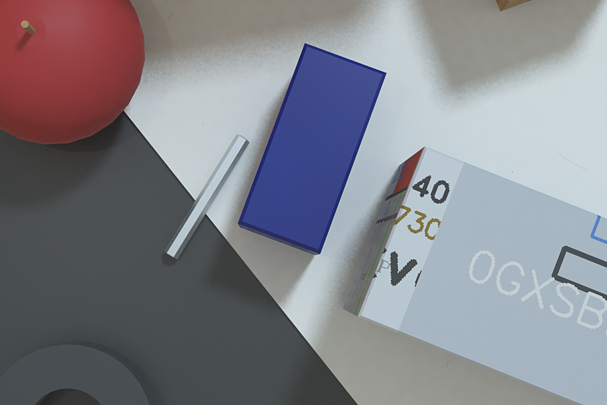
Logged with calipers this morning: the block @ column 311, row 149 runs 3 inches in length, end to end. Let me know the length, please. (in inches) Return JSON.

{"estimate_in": 3}

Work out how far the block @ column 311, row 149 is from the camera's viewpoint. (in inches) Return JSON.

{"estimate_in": 16.3}

